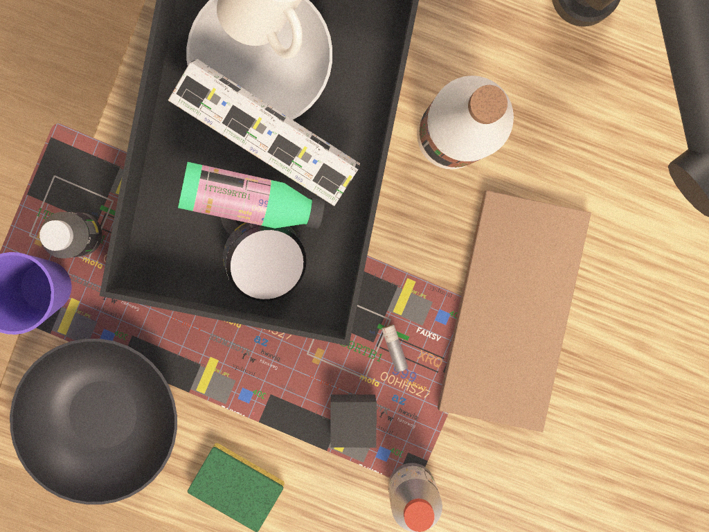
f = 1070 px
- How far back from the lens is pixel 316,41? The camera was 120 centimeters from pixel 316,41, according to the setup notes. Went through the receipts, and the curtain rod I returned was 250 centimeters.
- 120 centimeters.
